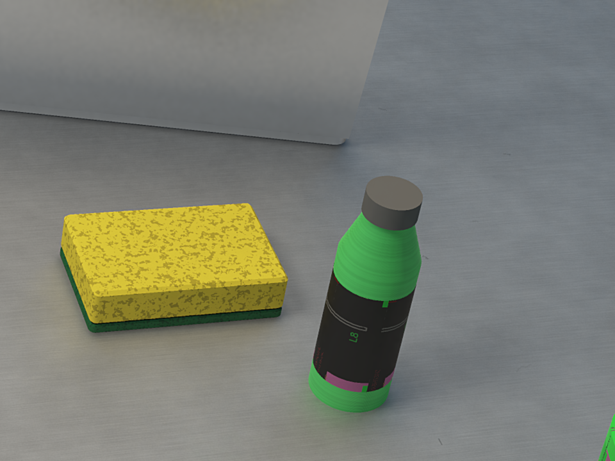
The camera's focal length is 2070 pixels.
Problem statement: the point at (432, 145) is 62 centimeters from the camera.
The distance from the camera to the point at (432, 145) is 62 centimeters.
